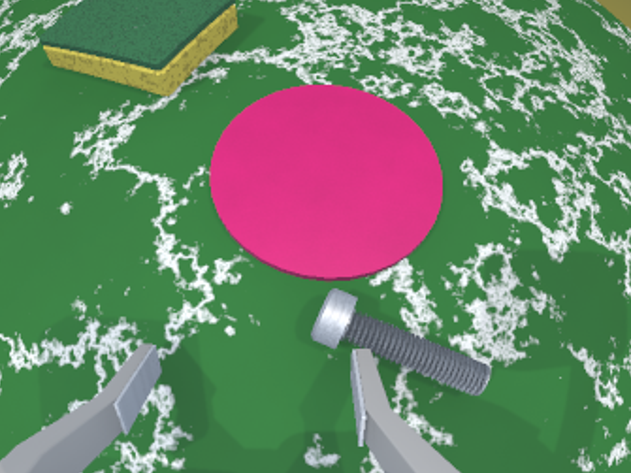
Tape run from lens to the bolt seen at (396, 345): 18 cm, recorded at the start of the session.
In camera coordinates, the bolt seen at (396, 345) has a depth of 18 cm.
